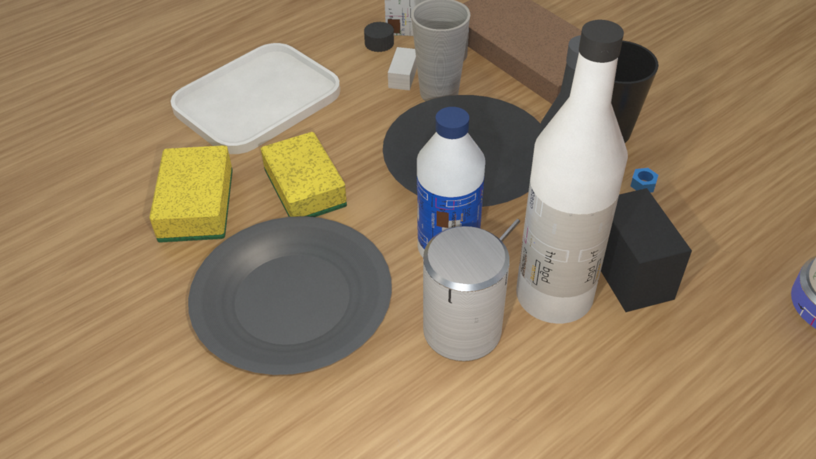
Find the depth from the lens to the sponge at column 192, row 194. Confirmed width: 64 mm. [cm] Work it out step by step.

Real size = 6.4 cm (from the question)
Opposite edges: (154, 193), (229, 193)
Size in pixels = 229 - 154 = 75 px
Focal length ≈ 830 px
Depth = focal length * real size / size in pixels = 830 * 6.4 / 75 = 70.8 cm
